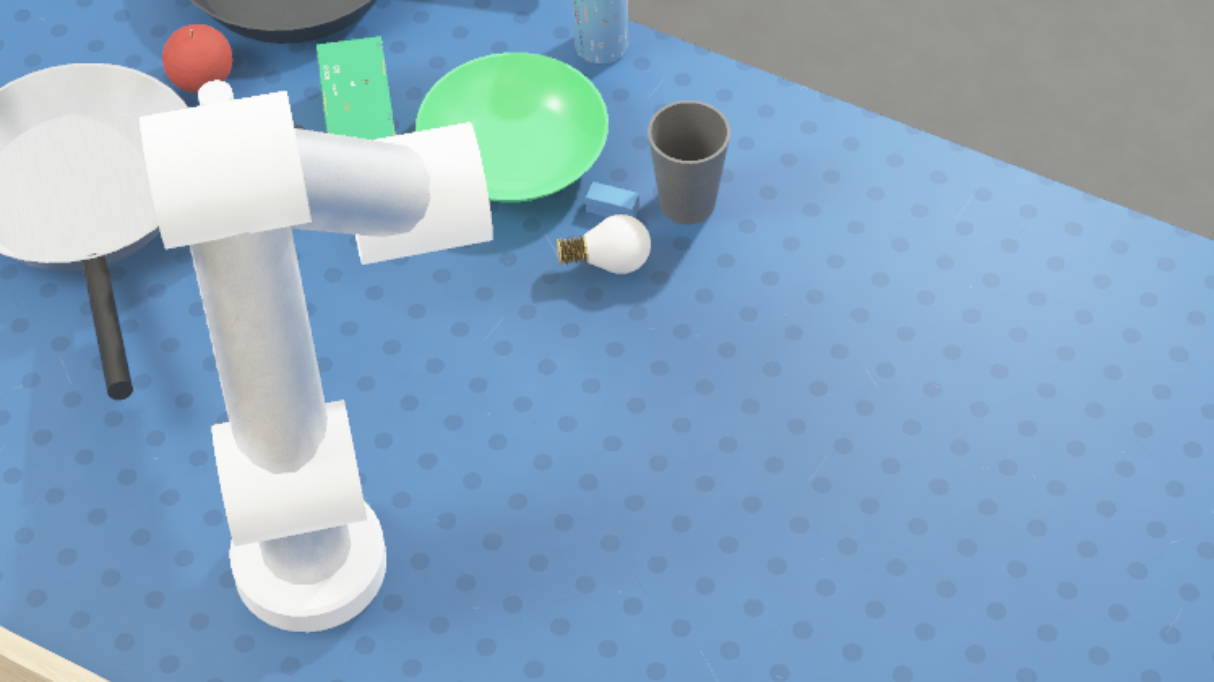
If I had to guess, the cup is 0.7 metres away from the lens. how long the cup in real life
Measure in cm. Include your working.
Distance ~ 221.3 cm
Endpoints: (688, 101), (688, 223)
Size in pixels = 223 - 101 = 122 px
Focal length ~ 2420 px
Physical size = distance * size in pixels / focal length = 221.3 * 122 / 2420 = 11.2 cm
